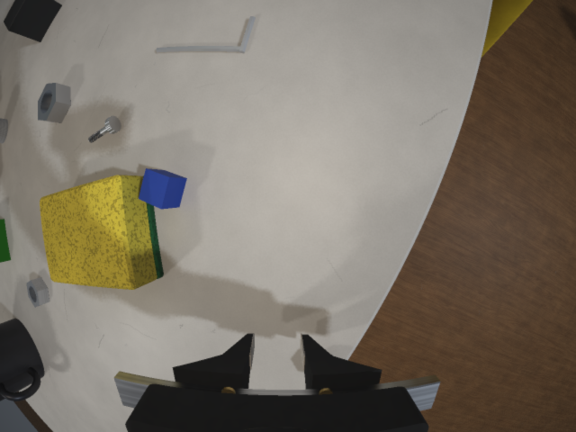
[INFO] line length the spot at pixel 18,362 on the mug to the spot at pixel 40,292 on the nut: 5in
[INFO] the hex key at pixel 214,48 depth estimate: 6in
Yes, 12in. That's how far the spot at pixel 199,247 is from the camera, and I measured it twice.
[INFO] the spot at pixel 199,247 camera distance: 12in
